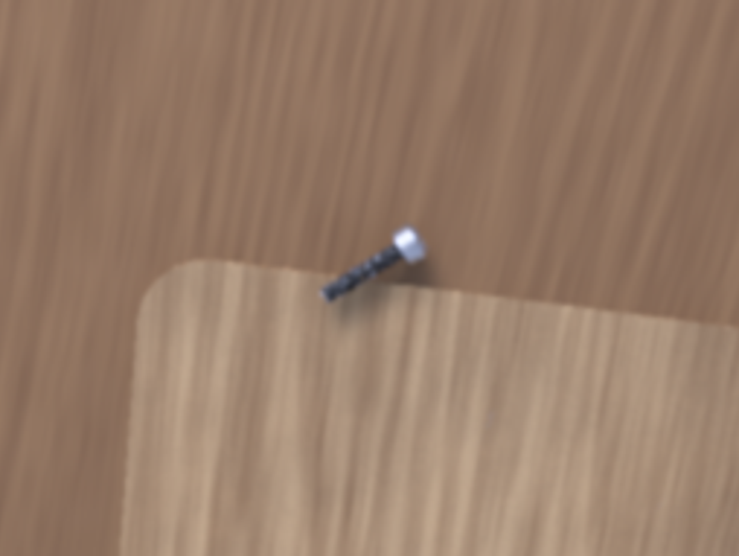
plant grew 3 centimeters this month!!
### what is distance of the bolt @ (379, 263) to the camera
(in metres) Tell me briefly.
Close to 0.252 metres.

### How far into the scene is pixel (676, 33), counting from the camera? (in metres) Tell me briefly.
Somewhere near 0.242 metres.

